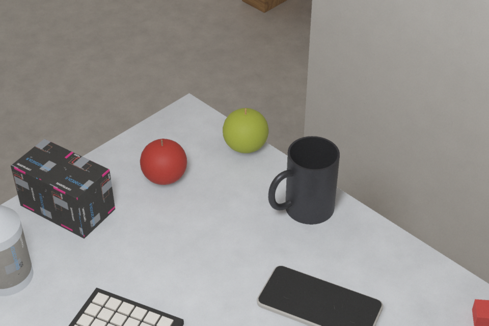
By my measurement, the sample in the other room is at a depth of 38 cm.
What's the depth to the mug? 118.8 cm
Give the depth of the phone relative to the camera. 112.8 cm
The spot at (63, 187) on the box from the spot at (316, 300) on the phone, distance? 37.8 cm
